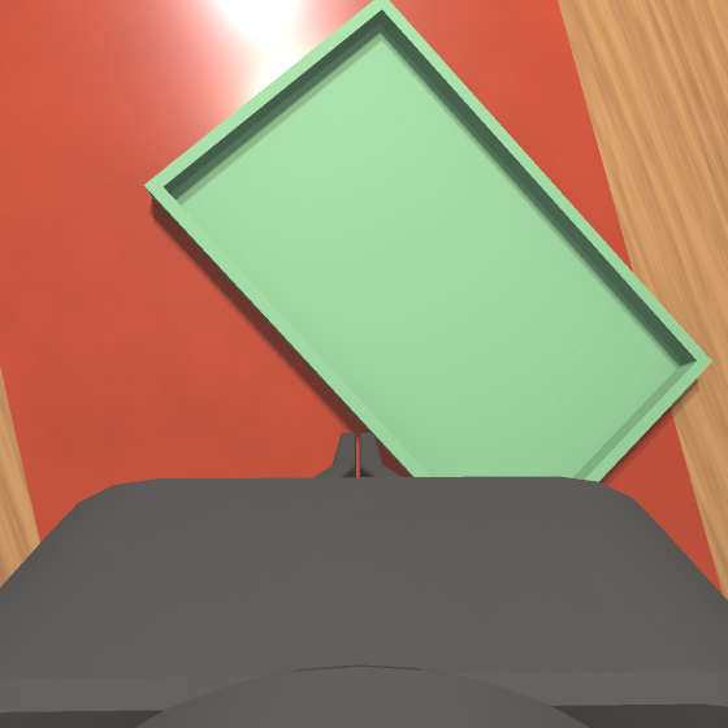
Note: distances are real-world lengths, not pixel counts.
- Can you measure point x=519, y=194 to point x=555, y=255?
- 3.2 cm
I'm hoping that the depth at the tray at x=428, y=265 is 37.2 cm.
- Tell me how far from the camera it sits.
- 23.7 cm
